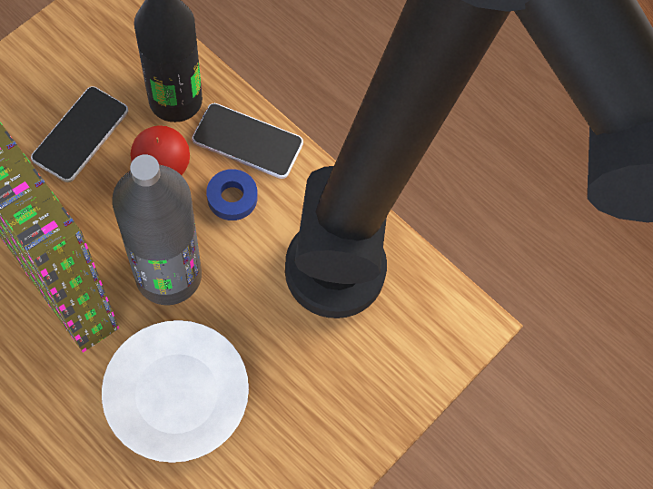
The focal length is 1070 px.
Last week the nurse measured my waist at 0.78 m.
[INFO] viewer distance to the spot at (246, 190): 1.448 m
